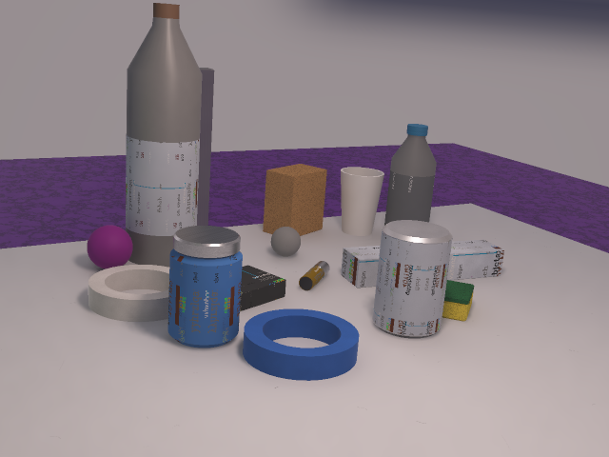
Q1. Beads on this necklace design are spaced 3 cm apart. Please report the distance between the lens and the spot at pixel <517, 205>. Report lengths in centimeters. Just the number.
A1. 500.6

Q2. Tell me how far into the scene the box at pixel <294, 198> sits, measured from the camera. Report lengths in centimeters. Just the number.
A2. 110.1

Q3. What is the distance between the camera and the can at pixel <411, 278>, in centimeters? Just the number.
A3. 78.9

